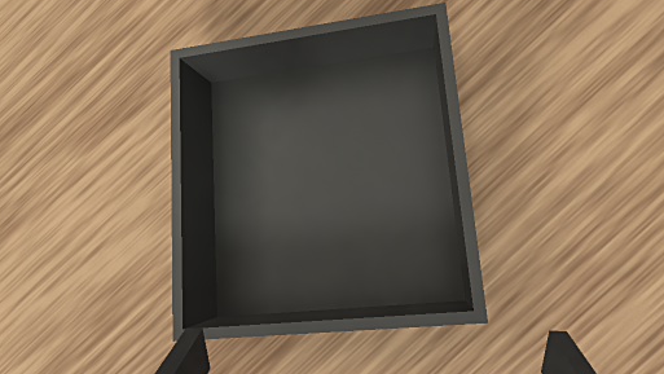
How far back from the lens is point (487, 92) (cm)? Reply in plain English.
Close to 18.2 centimeters.
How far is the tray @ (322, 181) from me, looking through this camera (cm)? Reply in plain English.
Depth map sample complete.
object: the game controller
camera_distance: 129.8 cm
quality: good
It's roughly 19.2 centimeters from the lens.
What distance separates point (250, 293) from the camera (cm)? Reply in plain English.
I'd say 19.2 centimeters.
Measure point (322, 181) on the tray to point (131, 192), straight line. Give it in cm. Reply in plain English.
Straight line: 11.2 centimeters.
